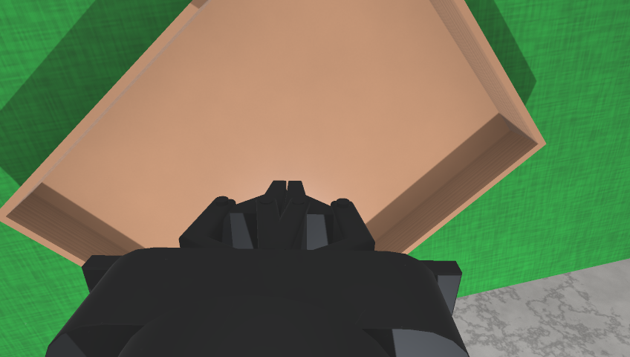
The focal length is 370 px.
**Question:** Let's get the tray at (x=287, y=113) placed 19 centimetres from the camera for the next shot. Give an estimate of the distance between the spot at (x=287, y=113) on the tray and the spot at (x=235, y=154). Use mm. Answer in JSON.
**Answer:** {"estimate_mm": 40}

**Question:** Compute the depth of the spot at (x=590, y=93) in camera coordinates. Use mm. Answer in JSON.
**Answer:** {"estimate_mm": 247}

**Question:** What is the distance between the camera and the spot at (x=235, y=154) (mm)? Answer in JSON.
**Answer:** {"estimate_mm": 218}

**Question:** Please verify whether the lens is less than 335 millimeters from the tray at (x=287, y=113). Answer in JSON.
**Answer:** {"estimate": true}

